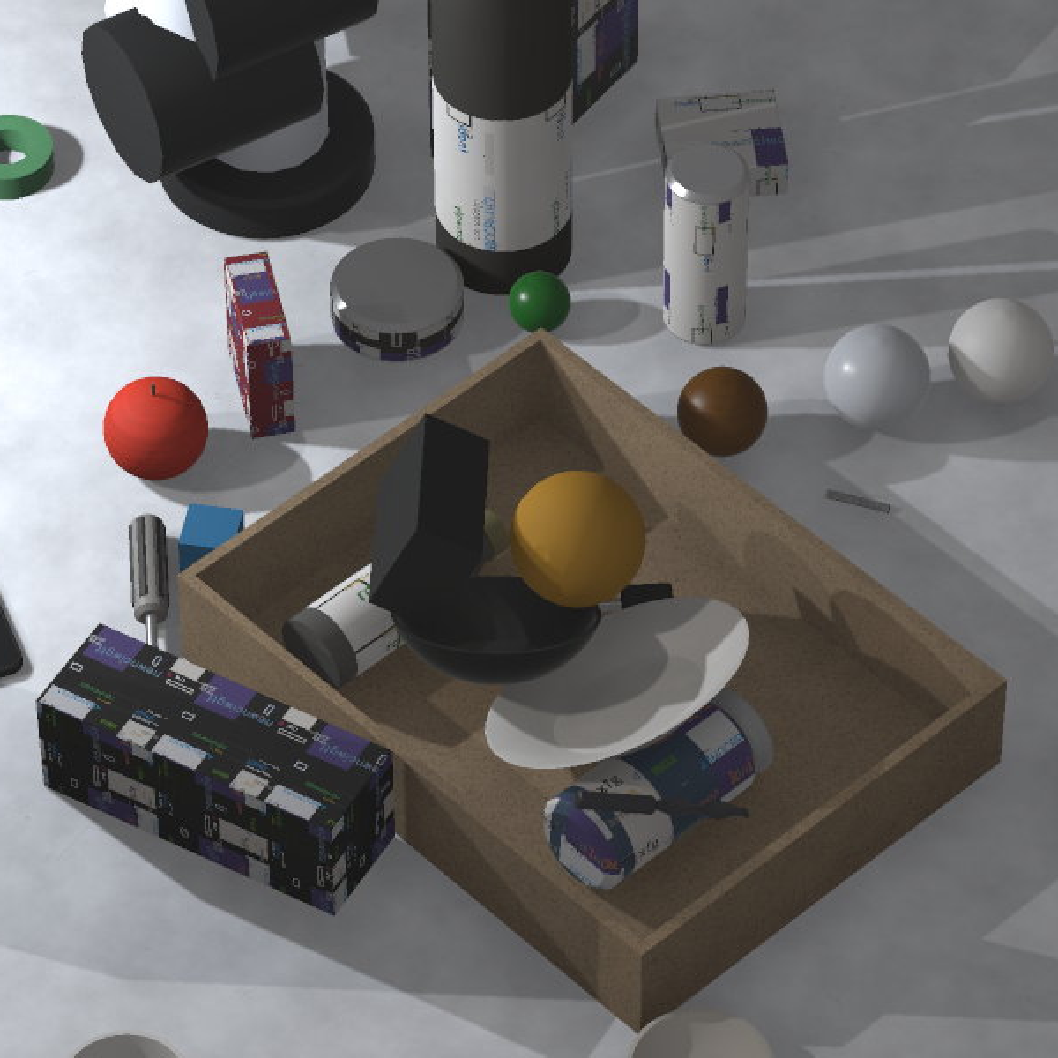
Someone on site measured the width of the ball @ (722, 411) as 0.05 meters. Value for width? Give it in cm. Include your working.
Real size: about 5.0 cm (your figure)
No estimate is needed, so the answer is 5.0 cm.
